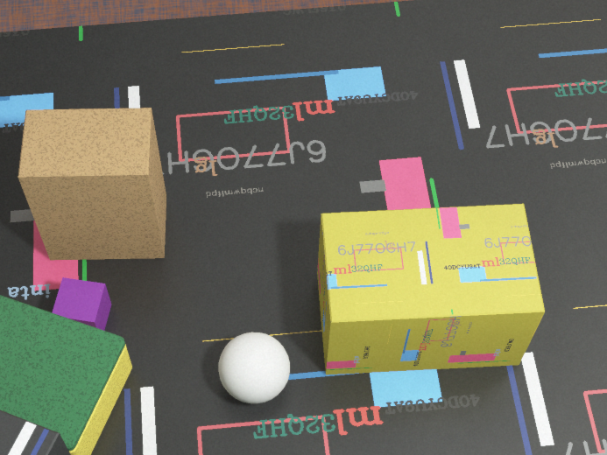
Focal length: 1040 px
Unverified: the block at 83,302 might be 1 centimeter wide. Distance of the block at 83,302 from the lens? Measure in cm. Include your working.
Actual span: about 3.4 cm
Edges: (57, 293), (109, 308)
Span in the image = sqrt((109 - 57)^2 + (308 - 293)^2) = 54 px
Depth = focal length * actual span / span in the image = 1040 * 3.4 / 54 = 65.5 cm
